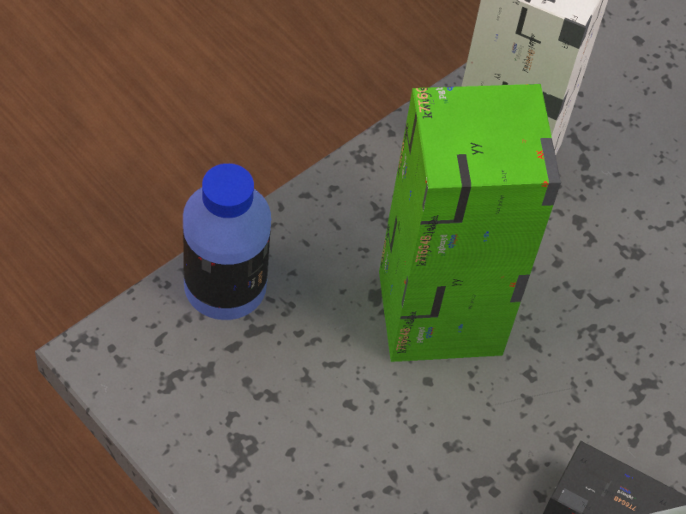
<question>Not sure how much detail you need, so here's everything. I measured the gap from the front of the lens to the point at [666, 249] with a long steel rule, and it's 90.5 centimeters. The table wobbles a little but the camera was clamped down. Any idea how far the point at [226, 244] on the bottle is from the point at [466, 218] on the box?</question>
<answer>Approximately 12.9 centimeters.</answer>
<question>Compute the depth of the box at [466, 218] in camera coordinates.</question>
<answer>Approximately 74.1 centimeters.</answer>
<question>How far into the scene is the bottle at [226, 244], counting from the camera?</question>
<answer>Approximately 80.2 centimeters.</answer>
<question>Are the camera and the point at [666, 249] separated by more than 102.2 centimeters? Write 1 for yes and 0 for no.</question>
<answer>0</answer>
